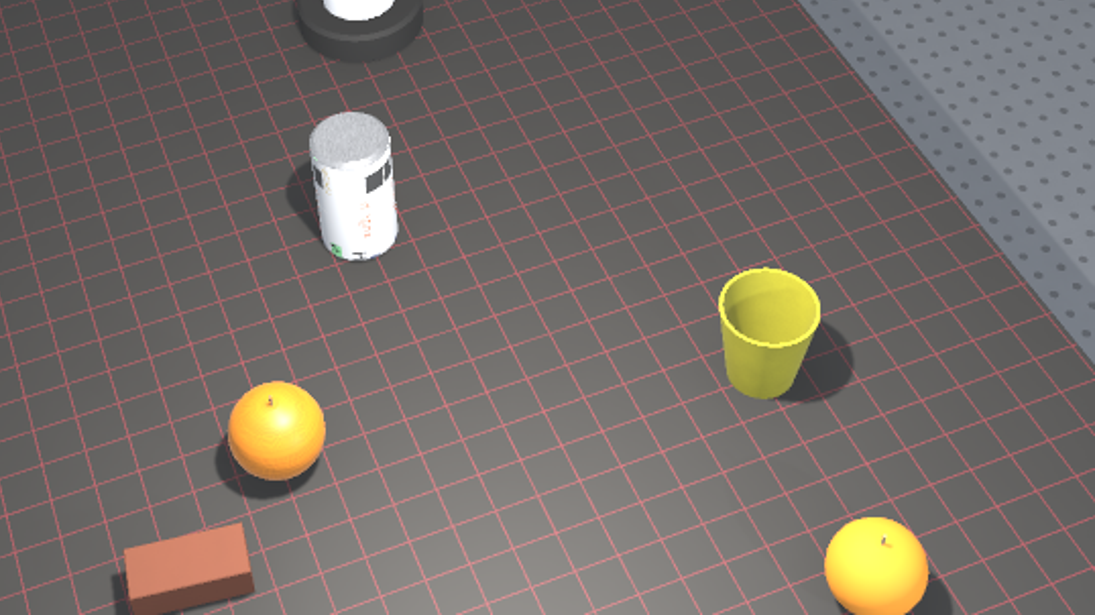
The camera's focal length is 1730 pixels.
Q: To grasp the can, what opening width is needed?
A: 0.06 m
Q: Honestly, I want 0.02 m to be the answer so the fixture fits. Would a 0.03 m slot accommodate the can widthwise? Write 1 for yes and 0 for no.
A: 0
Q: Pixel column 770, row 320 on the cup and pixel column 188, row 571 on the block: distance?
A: 0.49 m
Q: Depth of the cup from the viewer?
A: 1.38 m
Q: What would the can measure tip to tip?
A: 0.13 m
